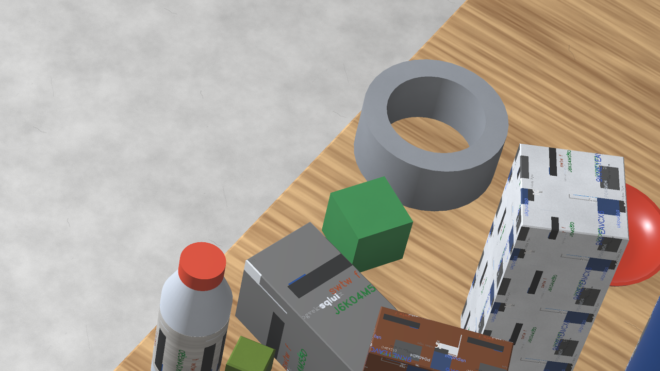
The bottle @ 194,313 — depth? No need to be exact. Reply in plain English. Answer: The depth is 1.3 meters.
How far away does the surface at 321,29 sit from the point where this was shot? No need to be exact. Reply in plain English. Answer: About 2.8 meters.
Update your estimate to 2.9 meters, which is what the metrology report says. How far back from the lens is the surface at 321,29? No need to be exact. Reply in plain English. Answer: It's 2.9 meters away.
